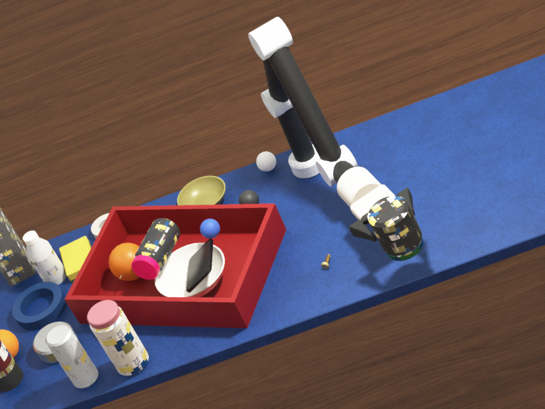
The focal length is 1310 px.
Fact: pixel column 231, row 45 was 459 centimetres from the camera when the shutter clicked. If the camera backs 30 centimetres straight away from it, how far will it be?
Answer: 489 centimetres
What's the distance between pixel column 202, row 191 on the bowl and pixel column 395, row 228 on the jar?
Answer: 62 centimetres
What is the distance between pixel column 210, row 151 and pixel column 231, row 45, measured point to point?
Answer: 56 centimetres
